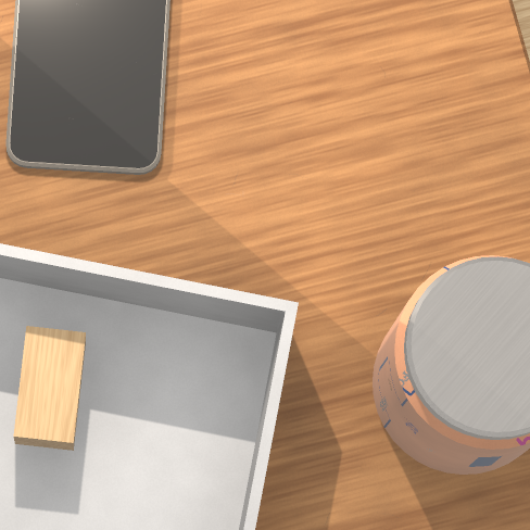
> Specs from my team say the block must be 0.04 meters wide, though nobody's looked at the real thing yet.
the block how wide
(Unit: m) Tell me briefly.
0.03 meters, roughly.
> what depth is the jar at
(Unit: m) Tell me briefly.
Depth: 1.47 meters.
